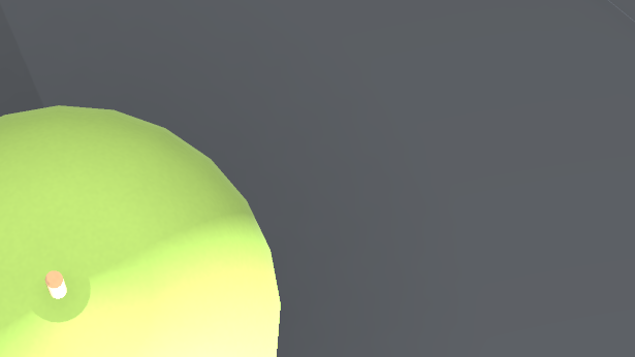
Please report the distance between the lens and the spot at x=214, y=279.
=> 41.6 centimetres.
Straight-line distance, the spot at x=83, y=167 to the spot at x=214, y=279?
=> 2.5 centimetres.
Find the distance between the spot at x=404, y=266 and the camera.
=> 47.1 centimetres.
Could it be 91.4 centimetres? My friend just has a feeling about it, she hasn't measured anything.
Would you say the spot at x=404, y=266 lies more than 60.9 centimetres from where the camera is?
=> No.
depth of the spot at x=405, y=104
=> 47.5 centimetres.
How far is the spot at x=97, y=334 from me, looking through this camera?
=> 40.8 centimetres.
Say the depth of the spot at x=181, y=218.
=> 41.6 centimetres.
